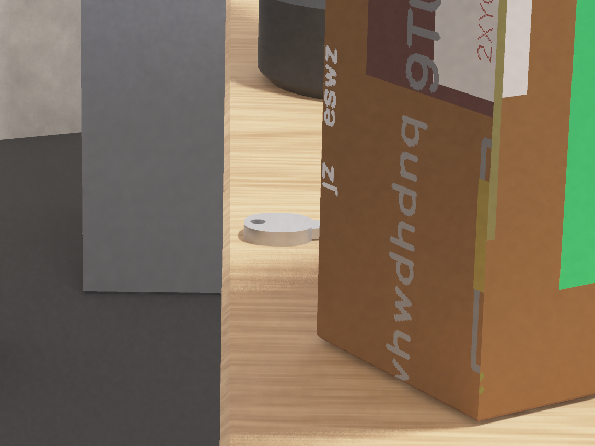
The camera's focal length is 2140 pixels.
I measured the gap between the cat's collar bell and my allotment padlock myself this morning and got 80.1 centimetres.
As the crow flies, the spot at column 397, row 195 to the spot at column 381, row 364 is 3.9 centimetres.
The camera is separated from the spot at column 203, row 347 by 252.6 centimetres.
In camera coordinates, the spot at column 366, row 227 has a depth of 45.6 centimetres.
